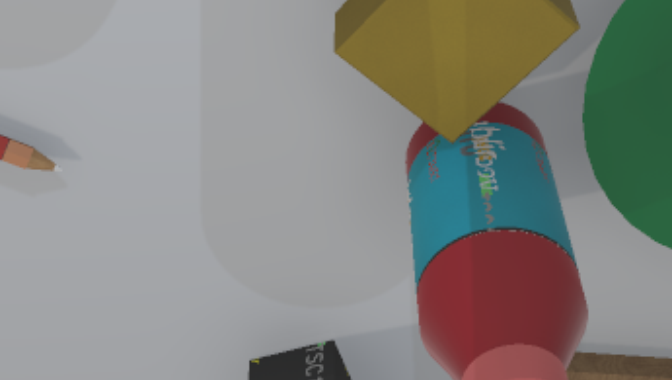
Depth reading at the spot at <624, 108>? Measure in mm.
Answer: 391 millimetres
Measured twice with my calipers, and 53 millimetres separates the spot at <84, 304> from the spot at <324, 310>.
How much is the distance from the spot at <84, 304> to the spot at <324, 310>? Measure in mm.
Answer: 53 millimetres
